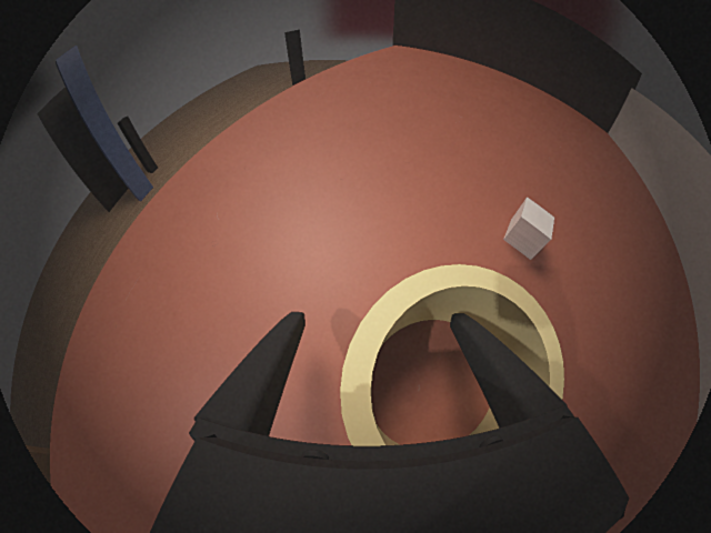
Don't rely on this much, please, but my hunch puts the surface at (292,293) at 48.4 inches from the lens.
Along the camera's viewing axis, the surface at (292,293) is 5.4 inches out.
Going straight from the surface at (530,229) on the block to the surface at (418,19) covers 39 inches.
